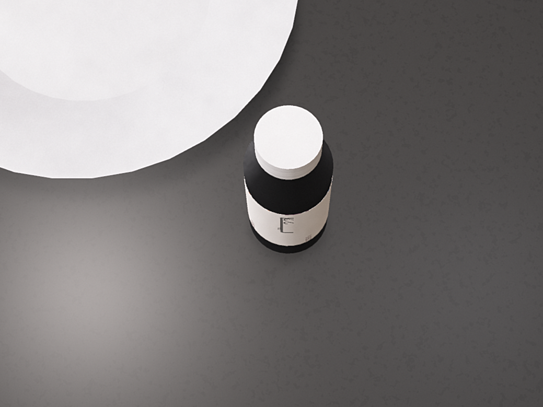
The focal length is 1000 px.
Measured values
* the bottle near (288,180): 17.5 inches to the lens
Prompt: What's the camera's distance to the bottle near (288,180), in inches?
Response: 17.5 inches

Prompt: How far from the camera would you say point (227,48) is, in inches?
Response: 22 inches

